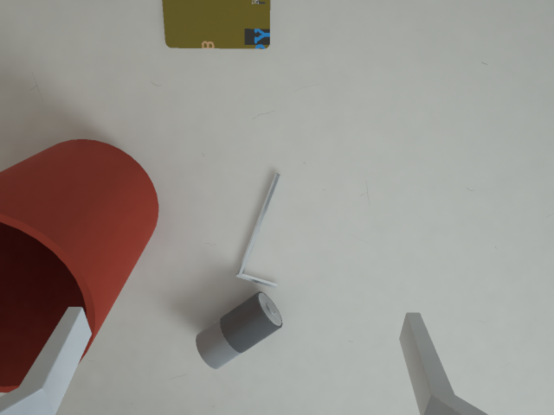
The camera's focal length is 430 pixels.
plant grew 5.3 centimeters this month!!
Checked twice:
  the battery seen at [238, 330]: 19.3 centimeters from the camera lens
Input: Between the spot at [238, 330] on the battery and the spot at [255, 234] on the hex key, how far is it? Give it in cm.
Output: 4.4
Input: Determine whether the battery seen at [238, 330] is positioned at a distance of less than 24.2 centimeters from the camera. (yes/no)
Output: Yes
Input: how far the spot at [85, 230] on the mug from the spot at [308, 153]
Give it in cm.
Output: 9.6
